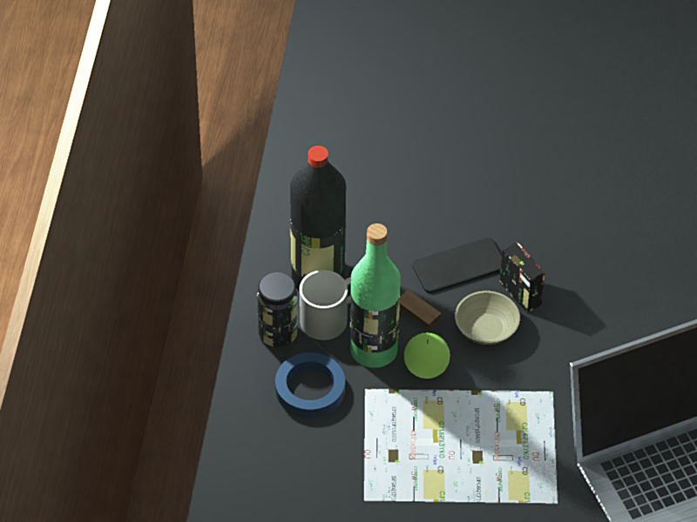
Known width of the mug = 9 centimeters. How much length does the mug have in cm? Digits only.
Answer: 14
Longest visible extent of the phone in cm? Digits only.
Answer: 18
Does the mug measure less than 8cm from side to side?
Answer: no
